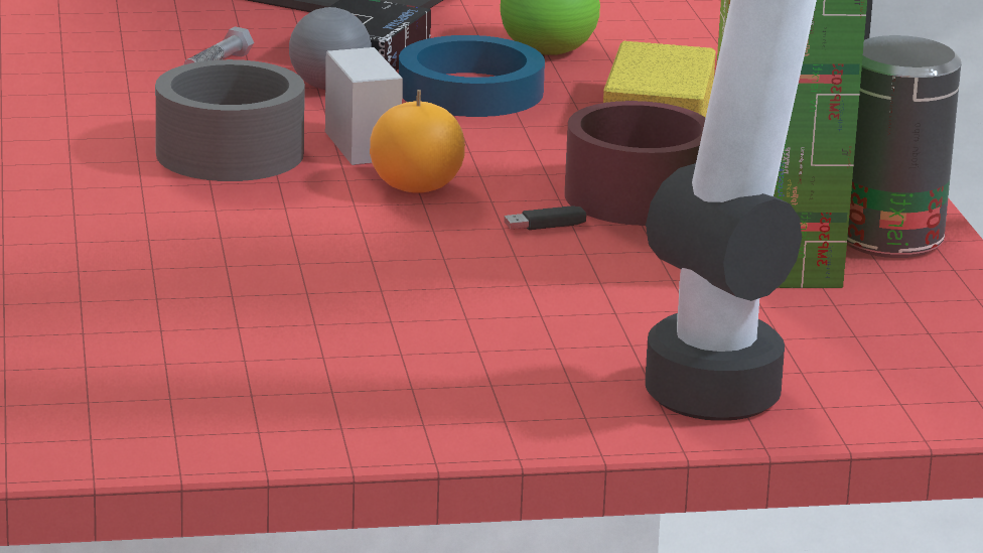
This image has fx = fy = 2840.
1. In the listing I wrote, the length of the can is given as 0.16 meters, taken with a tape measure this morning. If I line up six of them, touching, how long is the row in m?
0.96 meters
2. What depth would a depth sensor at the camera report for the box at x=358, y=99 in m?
2.19 meters
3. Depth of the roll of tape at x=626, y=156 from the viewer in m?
2.09 meters
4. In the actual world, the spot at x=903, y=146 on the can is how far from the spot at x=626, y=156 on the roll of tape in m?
0.2 meters
